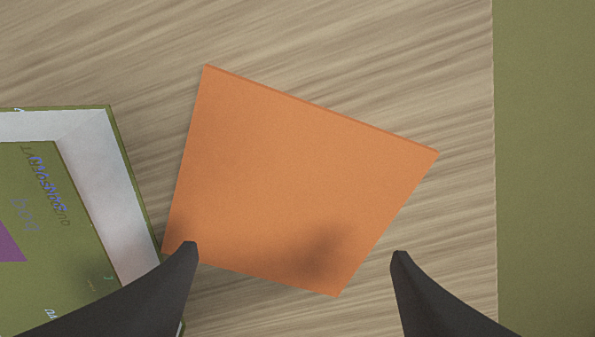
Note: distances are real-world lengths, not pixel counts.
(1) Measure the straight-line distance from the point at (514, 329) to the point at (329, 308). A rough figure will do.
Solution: 148 cm
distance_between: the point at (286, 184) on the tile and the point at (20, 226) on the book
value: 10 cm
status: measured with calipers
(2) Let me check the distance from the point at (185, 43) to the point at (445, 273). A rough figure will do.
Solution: I get 17 cm.
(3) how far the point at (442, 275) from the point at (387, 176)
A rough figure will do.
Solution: 8 cm
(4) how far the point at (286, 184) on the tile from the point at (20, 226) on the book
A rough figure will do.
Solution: It comes to 10 cm.
